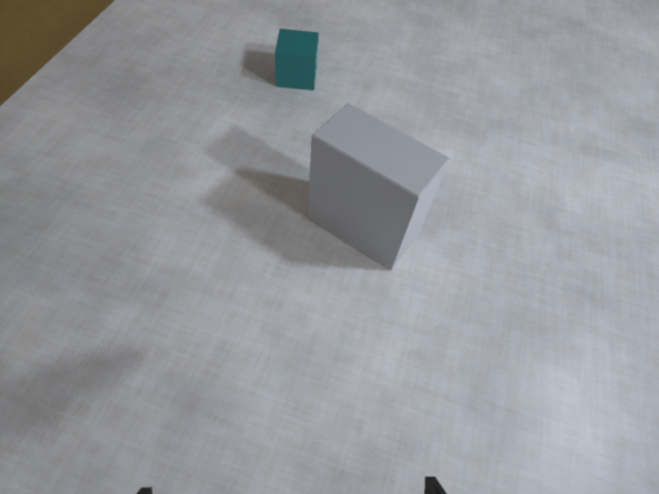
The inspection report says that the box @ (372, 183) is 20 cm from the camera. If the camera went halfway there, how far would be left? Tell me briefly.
Going by the figure you gave, it's 10 cm.
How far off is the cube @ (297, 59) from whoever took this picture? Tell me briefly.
That's 29.2 cm.
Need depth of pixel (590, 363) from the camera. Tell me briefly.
Depth: 22.1 cm.
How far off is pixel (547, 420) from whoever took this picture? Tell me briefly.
20.5 cm.
